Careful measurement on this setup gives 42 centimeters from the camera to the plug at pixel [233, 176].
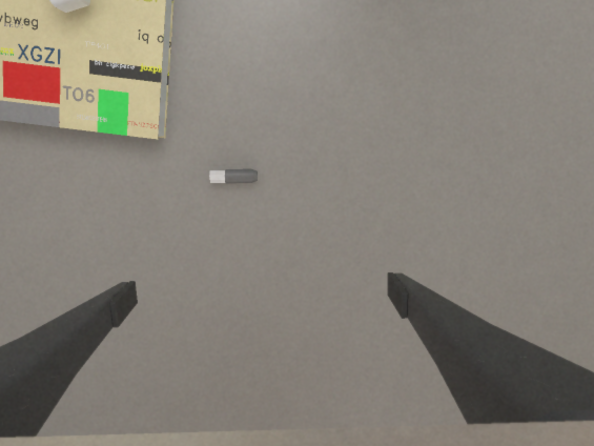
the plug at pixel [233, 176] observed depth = 42 centimeters
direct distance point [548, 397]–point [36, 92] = 43.5 centimeters
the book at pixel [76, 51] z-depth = 37.3 centimeters
